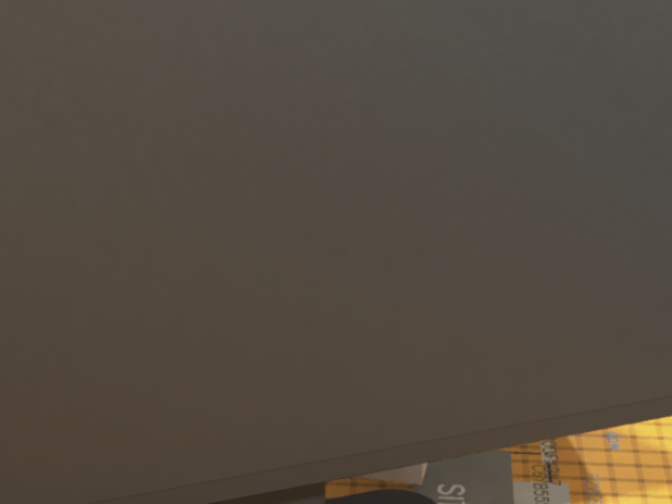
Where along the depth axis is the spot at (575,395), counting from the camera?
approximately 87.3 centimetres
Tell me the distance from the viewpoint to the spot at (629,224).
approximately 84.5 centimetres
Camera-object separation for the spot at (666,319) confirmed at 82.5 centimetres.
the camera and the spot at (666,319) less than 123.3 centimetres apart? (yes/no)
yes
